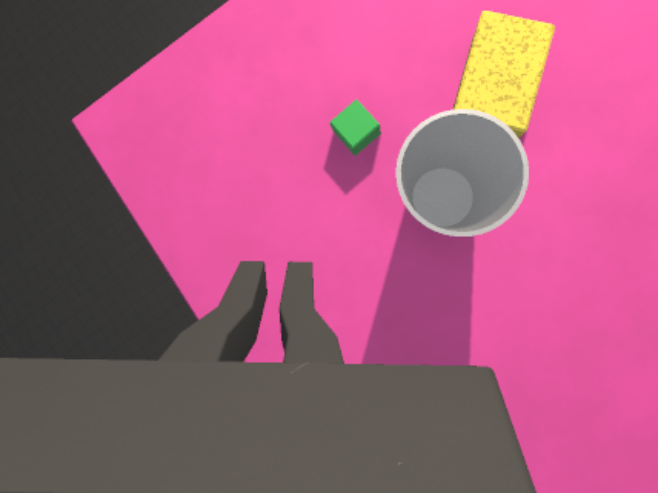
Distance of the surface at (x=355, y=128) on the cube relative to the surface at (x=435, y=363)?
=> roughly 8 in
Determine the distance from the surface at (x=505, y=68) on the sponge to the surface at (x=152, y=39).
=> roughly 54.2 in
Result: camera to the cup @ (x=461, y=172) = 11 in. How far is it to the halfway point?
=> 5.5 in
